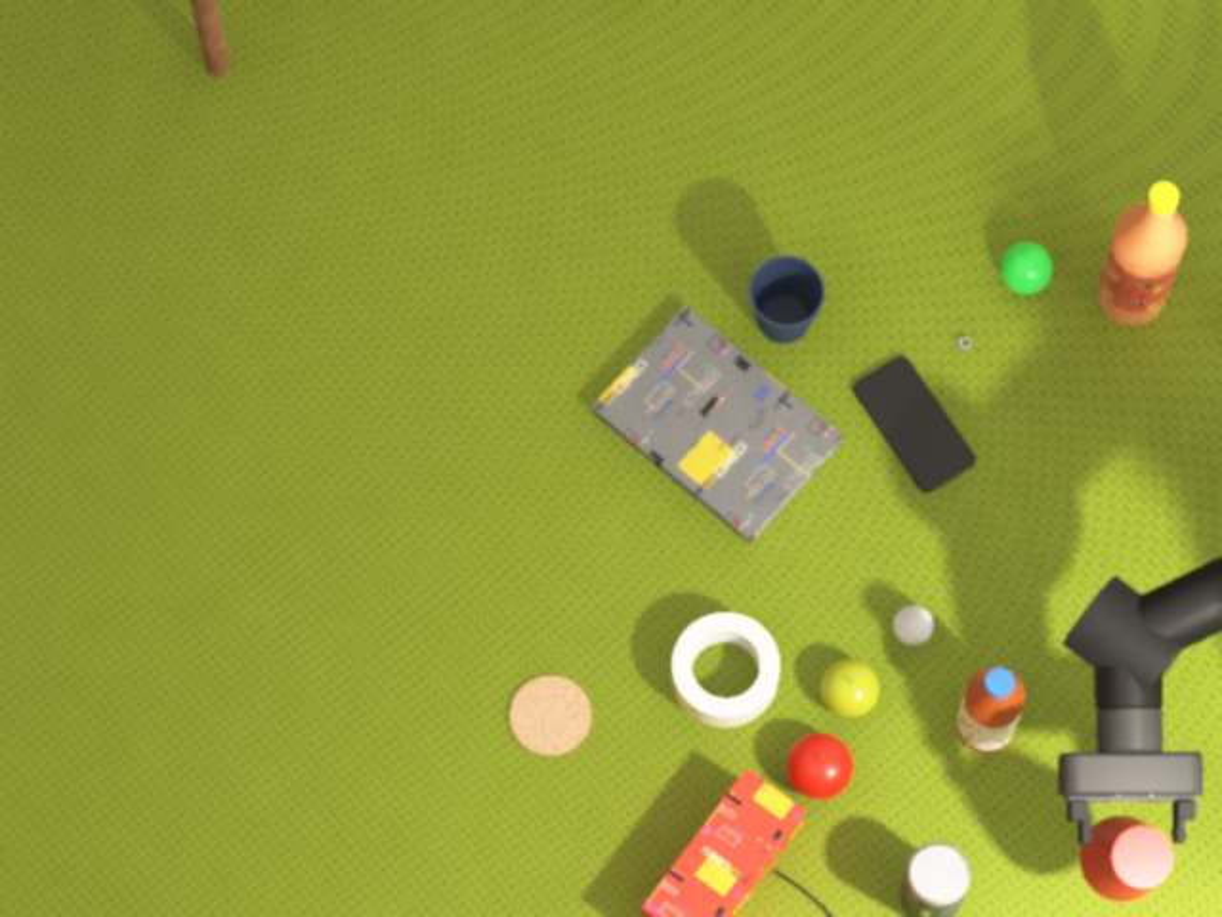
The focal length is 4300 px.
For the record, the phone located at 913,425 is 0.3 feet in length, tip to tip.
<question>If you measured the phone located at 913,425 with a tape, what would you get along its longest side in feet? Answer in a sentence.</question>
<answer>It's 0.3 feet.</answer>
